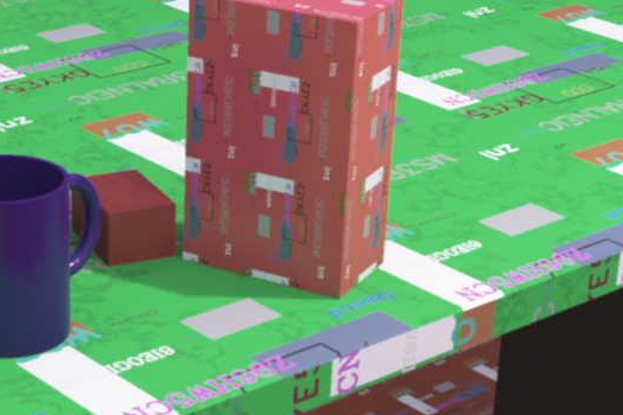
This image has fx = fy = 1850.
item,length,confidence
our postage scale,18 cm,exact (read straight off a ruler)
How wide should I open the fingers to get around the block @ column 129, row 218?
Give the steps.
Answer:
Depth ≈ 111.5 cm
Edges: (102, 219), (175, 213)
Size in the image = √((175 − 102)² + (219 − 213)²) = 73 px
Physical size = depth × size in the image ÷ focal length = 111.5 × 73 ÷ 1850 = 4.4 cm
